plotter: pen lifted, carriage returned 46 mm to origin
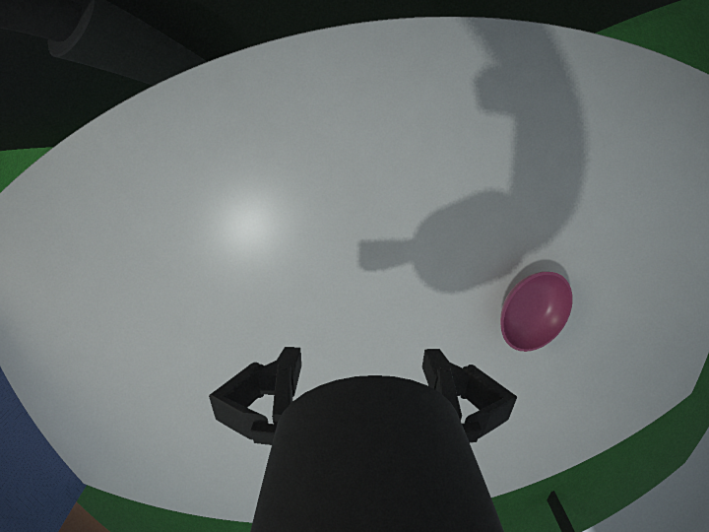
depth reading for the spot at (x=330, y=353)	313 mm
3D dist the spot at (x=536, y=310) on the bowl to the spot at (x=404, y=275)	158 mm
